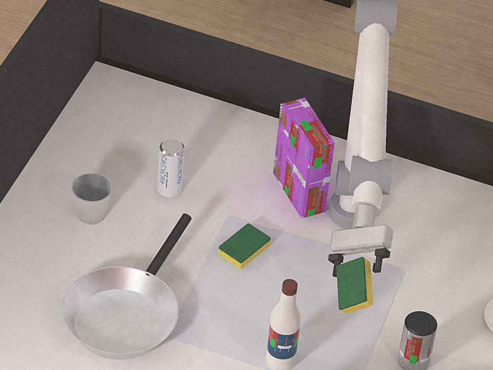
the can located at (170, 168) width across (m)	0.05
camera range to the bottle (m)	4.31
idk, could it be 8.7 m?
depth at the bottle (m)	4.31
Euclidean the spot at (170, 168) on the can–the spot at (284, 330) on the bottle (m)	0.53
